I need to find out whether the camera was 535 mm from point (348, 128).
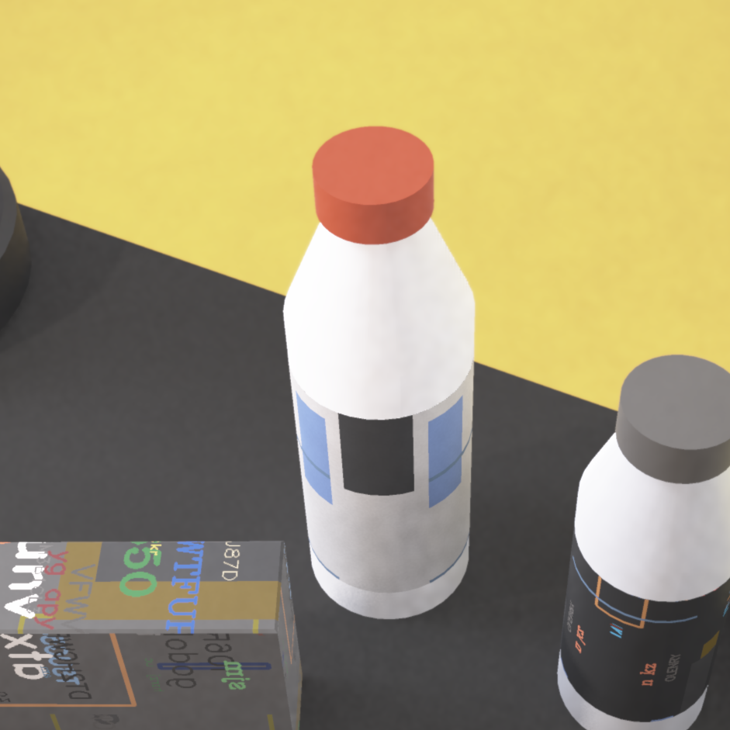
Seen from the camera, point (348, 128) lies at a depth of 1821 mm.
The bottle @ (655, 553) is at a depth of 358 mm.
